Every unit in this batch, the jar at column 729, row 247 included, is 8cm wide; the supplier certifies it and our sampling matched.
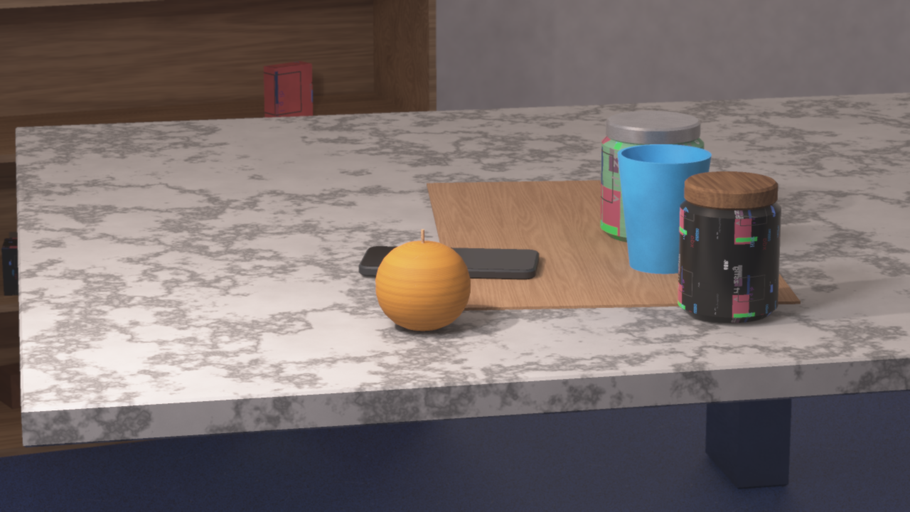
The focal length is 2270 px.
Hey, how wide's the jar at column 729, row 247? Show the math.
Physical size ≈ 8.0 cm (your figure)
Answer: 8.0 cm
